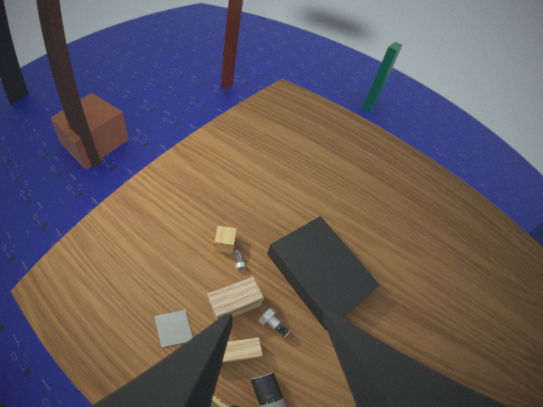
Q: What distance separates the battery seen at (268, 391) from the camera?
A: 0.28 meters
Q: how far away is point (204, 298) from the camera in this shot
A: 0.374 meters
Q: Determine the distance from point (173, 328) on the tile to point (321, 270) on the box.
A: 0.237 meters
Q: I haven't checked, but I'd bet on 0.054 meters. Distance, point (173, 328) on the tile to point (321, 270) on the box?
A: 0.237 meters
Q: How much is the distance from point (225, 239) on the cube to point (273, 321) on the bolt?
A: 0.144 meters
